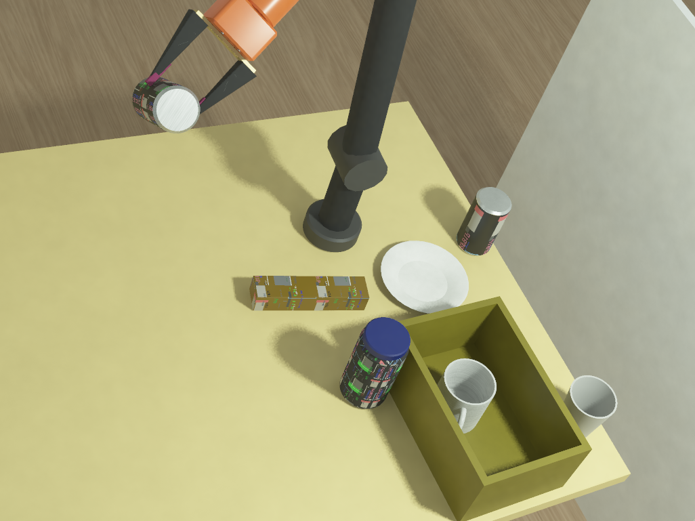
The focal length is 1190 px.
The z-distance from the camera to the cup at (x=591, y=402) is 1.98 meters.
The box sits 1.95 meters from the camera.
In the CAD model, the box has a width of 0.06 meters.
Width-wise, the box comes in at 0.06 meters.
